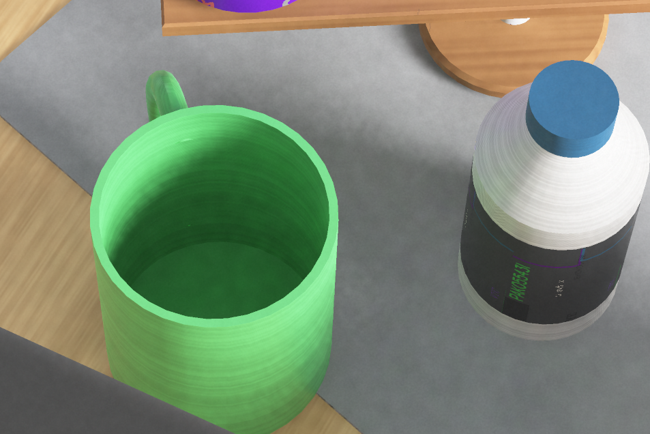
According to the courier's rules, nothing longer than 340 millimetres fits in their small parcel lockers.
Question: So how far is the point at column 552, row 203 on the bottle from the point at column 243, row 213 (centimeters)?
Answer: 12.9

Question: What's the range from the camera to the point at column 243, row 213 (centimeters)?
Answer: 96.3

